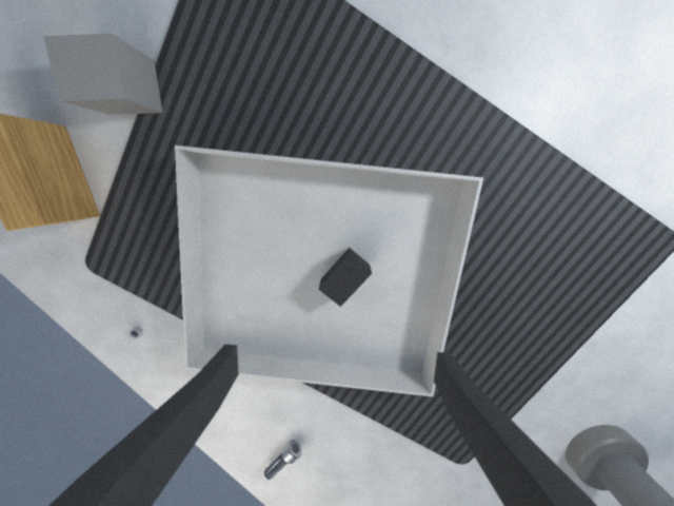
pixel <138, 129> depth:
293 mm
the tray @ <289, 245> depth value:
317 mm
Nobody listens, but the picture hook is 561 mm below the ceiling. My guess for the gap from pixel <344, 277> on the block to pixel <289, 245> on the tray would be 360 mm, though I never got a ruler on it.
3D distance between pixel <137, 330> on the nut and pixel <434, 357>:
371 mm
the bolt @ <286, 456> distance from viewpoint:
375 mm
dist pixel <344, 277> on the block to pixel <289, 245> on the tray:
78 mm
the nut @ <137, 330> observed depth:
352 mm
